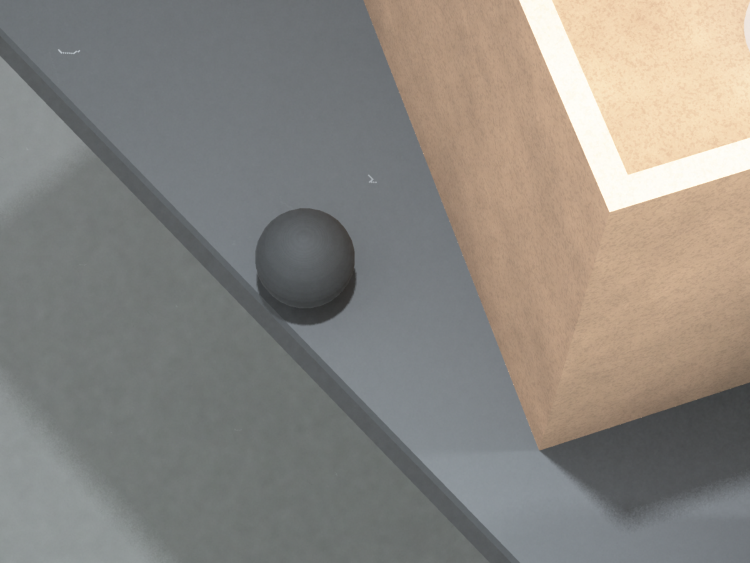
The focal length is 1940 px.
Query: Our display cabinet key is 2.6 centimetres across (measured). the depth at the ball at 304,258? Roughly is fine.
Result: About 75 centimetres
